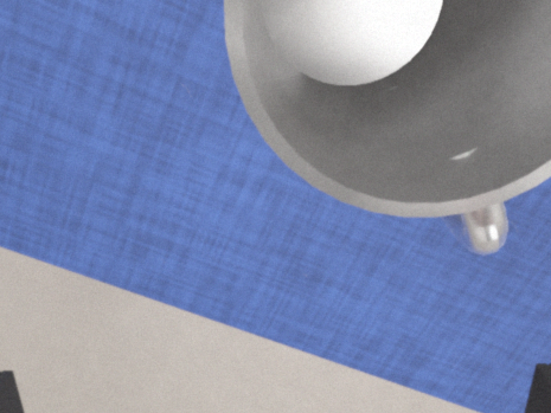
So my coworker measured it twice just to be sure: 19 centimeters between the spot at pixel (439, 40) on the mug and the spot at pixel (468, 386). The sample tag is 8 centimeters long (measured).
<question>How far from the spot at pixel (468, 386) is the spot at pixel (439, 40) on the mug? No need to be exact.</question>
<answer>19 centimeters</answer>
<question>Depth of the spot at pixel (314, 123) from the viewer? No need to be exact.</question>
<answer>13 centimeters</answer>
